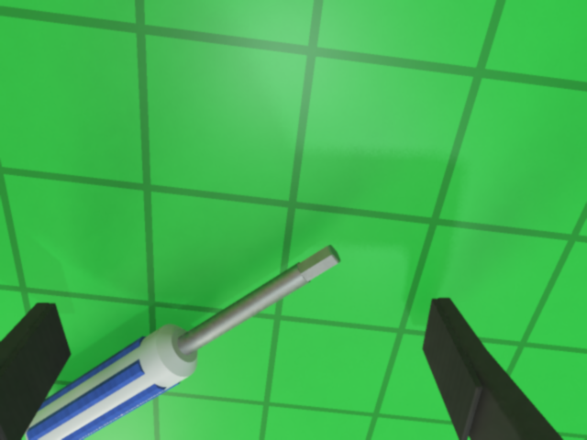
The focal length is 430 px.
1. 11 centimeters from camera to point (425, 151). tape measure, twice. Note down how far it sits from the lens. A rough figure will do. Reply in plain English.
Relative to the camera, point (425, 151) sits at a depth of 11 centimeters.
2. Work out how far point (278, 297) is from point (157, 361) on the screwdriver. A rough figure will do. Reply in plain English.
The segment joining point (157, 361) on the screwdriver and point (278, 297) has a length of 4 centimeters.
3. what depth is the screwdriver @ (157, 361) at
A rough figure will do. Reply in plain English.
The screwdriver @ (157, 361) has a depth from the camera of 12 centimeters.
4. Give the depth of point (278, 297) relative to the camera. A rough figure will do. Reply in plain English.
Point (278, 297) is at a depth of 12 centimeters.
